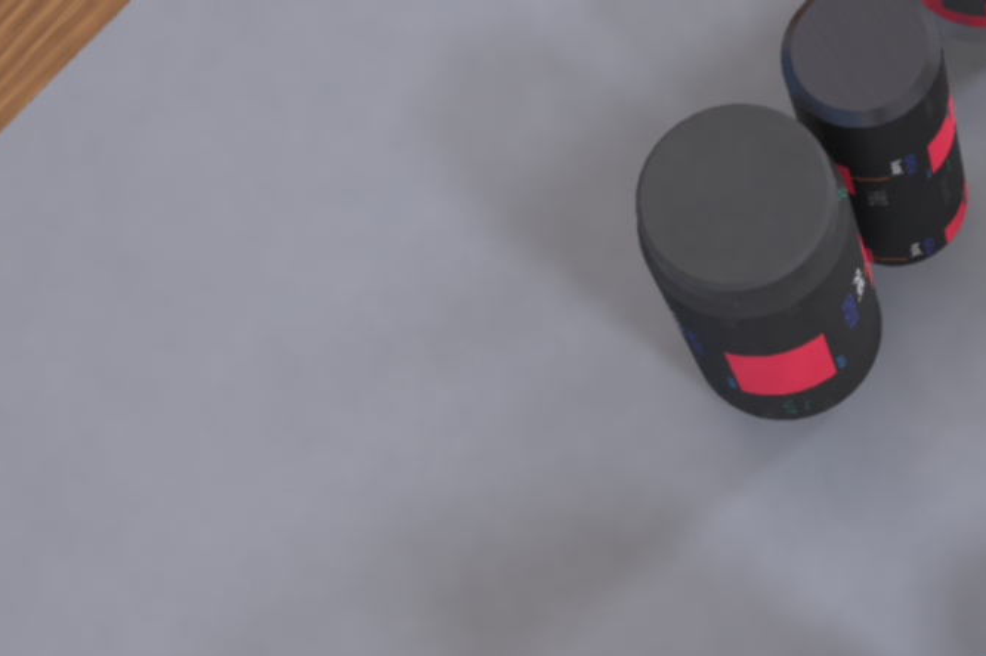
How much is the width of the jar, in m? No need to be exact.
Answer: About 0.07 metres
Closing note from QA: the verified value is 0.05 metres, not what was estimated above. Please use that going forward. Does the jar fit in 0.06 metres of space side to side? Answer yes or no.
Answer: Yes
